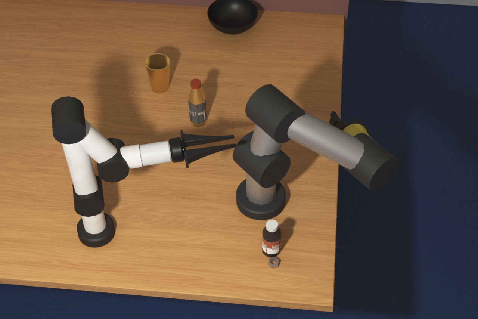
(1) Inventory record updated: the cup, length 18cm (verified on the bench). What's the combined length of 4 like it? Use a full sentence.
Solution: That would be 72cm.
